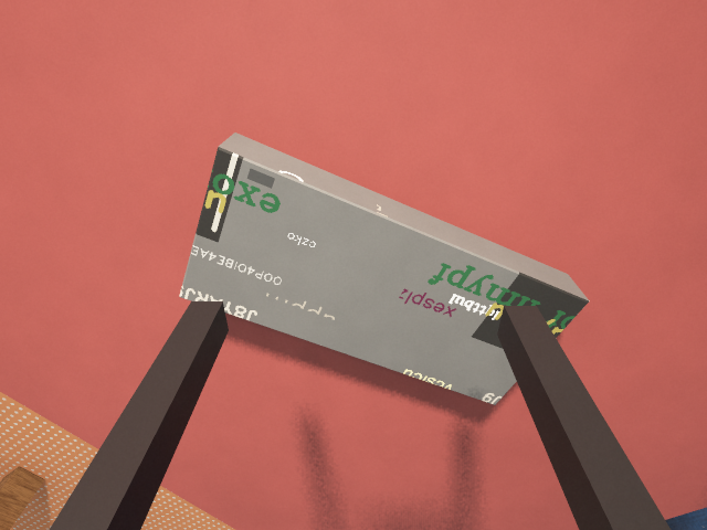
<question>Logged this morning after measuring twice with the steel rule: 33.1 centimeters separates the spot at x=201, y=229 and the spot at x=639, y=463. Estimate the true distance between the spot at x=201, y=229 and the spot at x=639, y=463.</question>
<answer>33.1 centimeters.</answer>
